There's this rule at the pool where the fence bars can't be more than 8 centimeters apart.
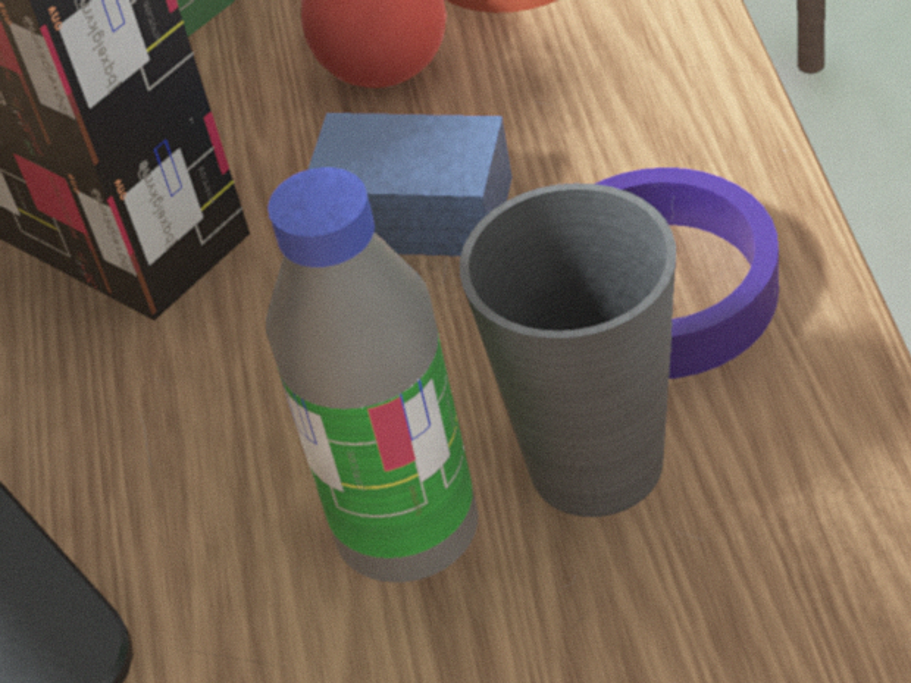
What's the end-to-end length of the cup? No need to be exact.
12 centimeters
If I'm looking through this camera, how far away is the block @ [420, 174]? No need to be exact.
76 centimeters
